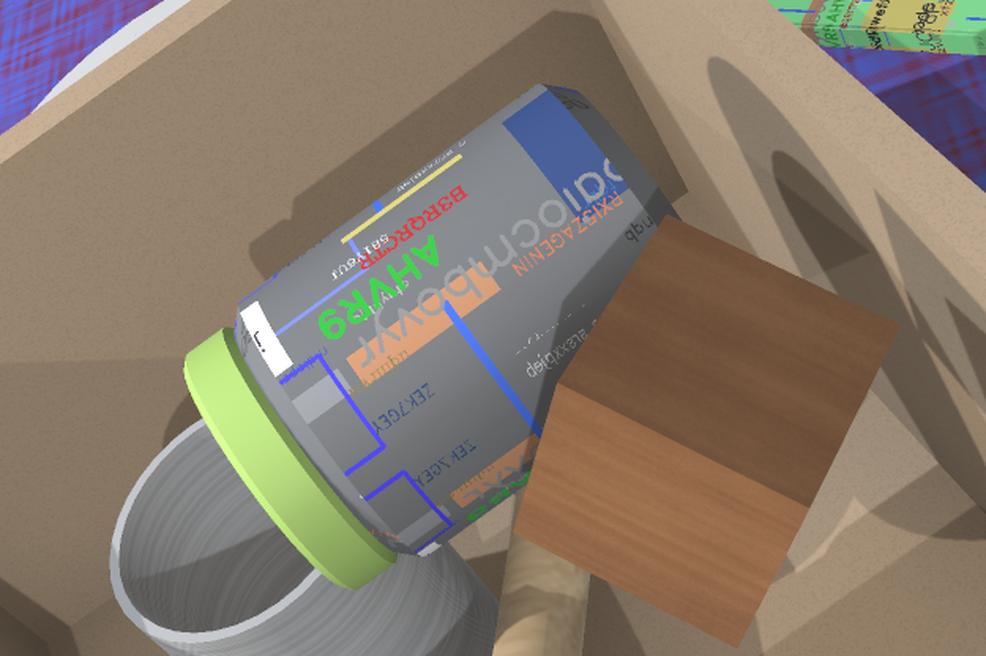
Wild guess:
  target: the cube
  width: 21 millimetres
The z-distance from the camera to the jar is 413 millimetres.
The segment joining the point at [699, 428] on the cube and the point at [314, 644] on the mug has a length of 173 millimetres.
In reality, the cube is 52 millimetres wide.
